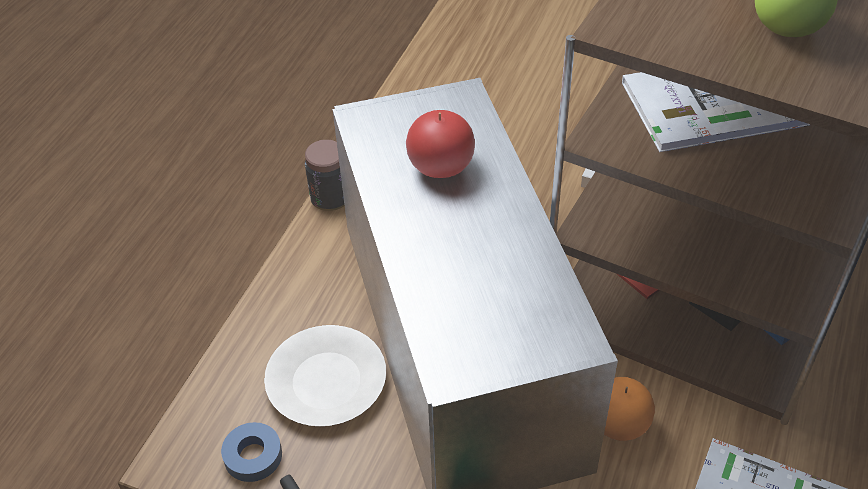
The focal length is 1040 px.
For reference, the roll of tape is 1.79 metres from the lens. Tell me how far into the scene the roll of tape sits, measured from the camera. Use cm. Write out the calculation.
Distance from the camera ≈ 179.0 cm (as stated)
There's nothing to calculate: the depth is 179.0 cm.
